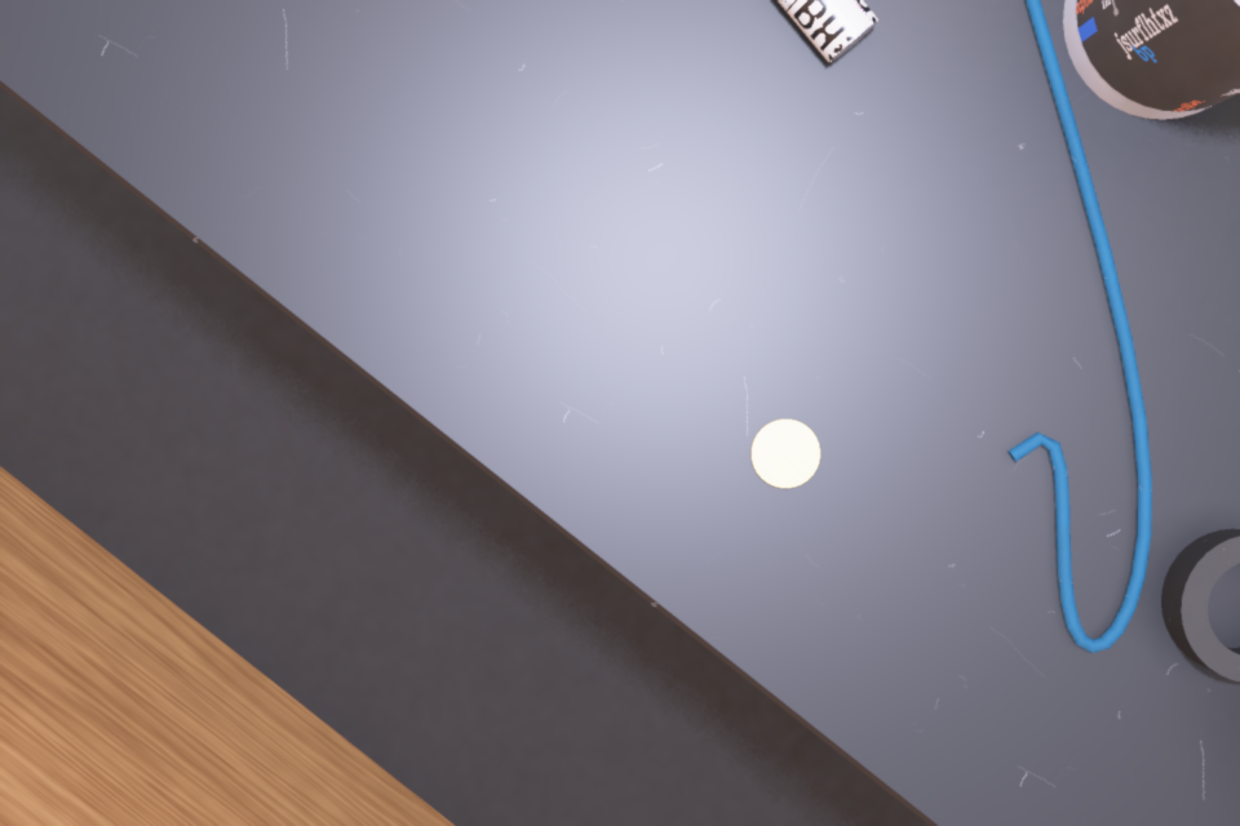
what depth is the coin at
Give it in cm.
52.4
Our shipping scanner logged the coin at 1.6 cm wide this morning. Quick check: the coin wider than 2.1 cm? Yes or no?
no
